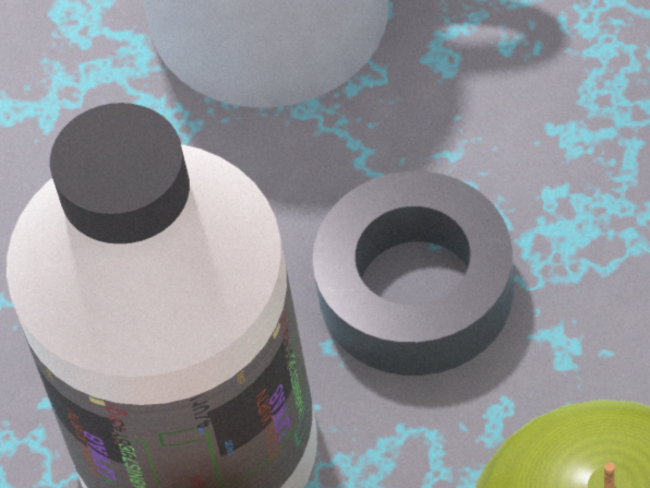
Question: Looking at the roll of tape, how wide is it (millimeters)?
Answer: 55 millimetres

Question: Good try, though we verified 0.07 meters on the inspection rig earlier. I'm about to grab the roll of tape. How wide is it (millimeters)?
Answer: 70 millimetres

